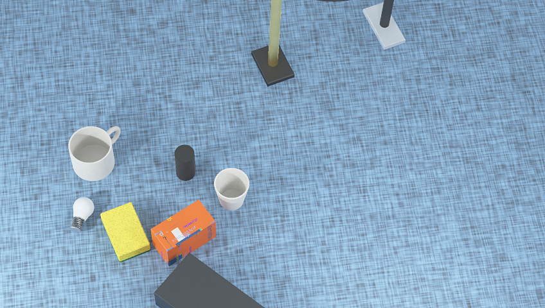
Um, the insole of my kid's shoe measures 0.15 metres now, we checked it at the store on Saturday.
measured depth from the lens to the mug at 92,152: 2.61 metres.
